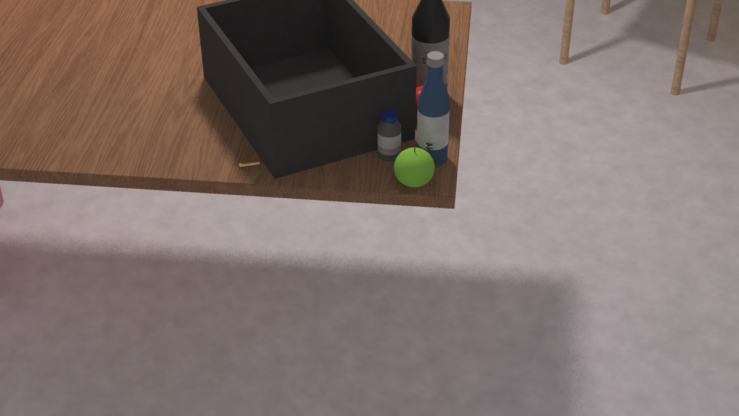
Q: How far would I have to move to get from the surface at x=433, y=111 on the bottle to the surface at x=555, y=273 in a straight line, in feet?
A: 3.5
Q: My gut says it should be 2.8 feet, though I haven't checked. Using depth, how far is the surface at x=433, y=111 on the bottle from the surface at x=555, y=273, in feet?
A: 3.5
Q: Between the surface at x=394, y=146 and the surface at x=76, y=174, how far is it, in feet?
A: 2
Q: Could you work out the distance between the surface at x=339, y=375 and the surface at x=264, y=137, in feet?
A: 2.7
